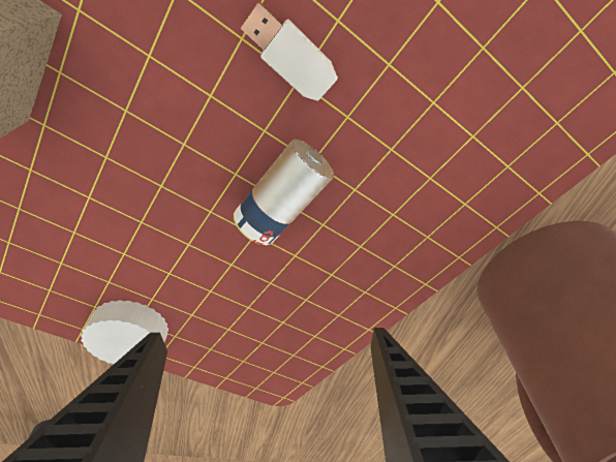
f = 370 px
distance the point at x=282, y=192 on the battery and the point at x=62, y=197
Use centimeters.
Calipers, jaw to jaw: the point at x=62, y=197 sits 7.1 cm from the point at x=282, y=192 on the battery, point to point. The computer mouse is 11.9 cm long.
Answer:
7.1 cm
